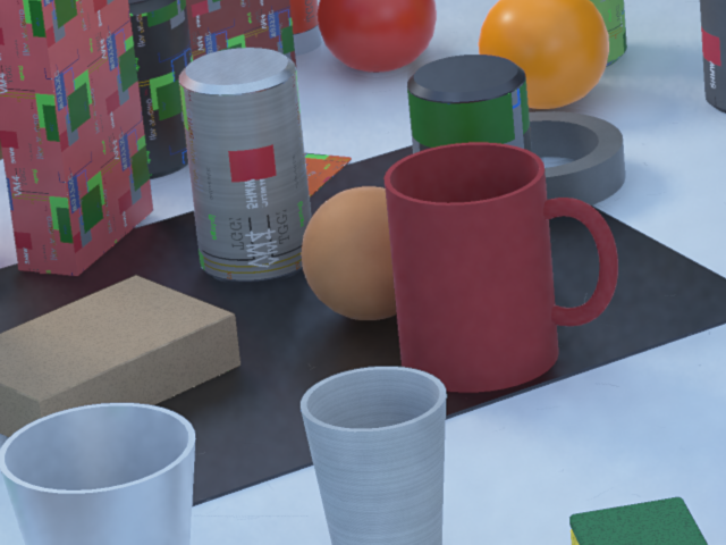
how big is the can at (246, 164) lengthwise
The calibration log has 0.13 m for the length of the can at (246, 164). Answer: 0.13 m end to end.
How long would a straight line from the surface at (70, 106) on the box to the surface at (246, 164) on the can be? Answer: Straight line: 0.11 m.
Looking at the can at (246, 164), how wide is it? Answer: 0.06 m wide.
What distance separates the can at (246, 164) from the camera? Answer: 1.95 m from the camera.
